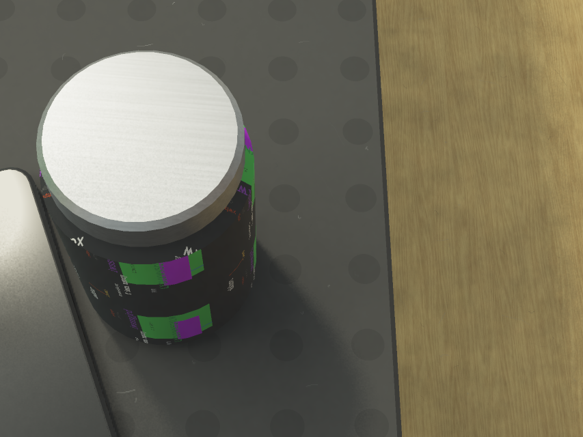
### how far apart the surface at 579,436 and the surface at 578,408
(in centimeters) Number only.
3.6

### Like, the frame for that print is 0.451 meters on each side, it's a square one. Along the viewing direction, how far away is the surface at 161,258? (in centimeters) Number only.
30.1

